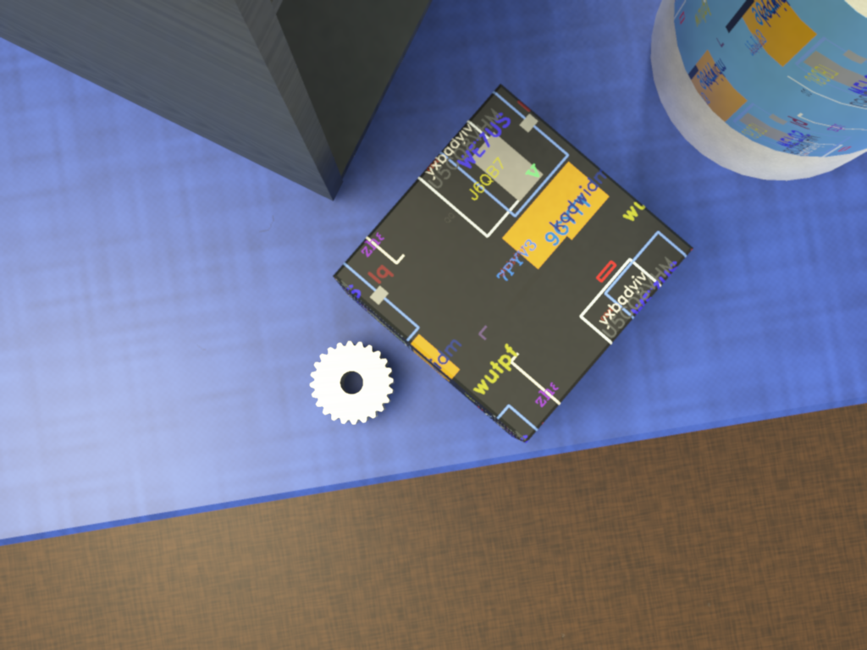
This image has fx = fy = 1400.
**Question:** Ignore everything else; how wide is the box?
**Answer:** 63 mm

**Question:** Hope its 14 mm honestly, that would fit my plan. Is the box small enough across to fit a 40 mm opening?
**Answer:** No

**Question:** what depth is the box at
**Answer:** 345 mm

